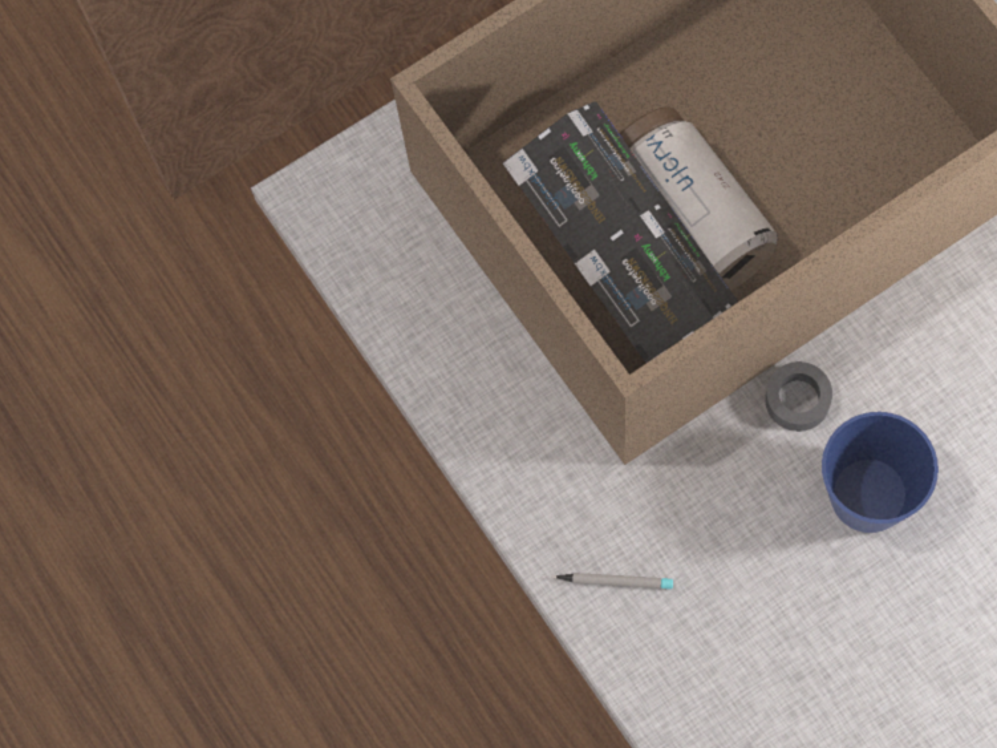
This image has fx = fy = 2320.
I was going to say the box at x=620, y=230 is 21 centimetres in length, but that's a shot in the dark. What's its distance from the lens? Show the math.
Physical size ~ 18.2 cm
Edge pixels: (547, 129), (692, 332)
Size in the image = sqrt((692 - 547)**2 + (332 - 129)**2) = 249 px
Distance from the camera = focal length * physical size / size in the image = 2320 * 18.2 / 249 = 169.6 cm
